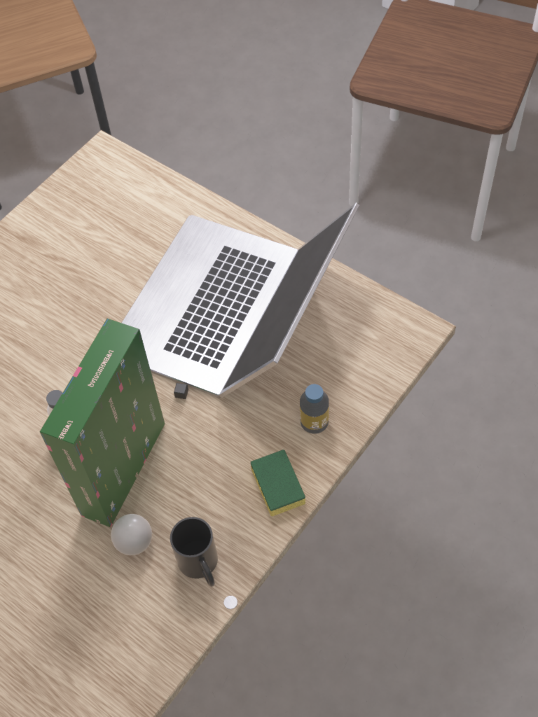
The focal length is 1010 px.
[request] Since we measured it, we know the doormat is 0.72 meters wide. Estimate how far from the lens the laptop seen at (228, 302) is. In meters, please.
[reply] 1.92
